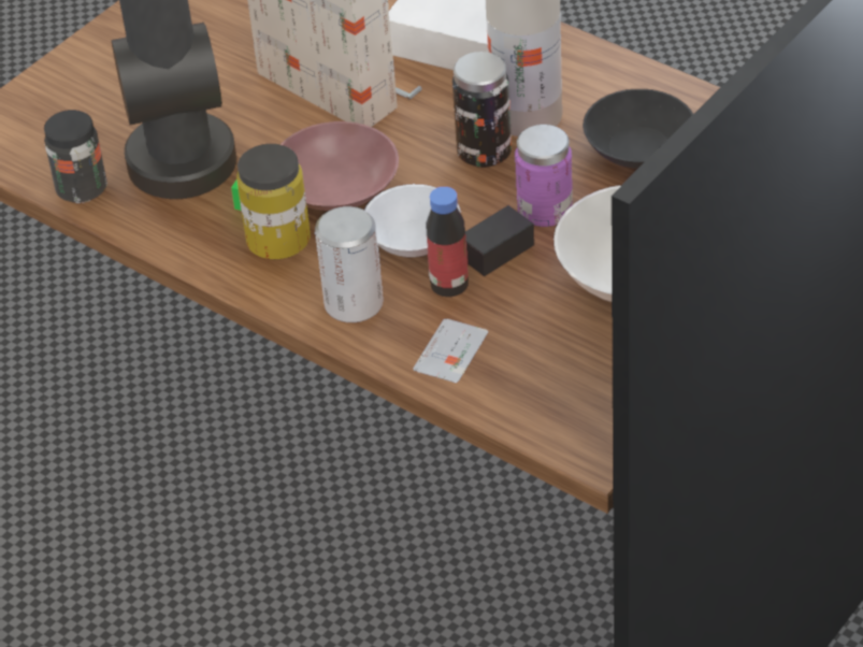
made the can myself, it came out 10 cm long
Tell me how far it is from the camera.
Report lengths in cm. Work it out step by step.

Actual span ≈ 10.0 cm (your figure)
Endpoints: (342, 207), (357, 321)
Span in the image = sqrt((357 - 342)^2 + (321 - 207)^2) = 115 px
Focal length ≈ 2370 px
Distance from the camera = focal length * actual span / span in the image = 2370 * 10.0 / 115 = 206.1 cm
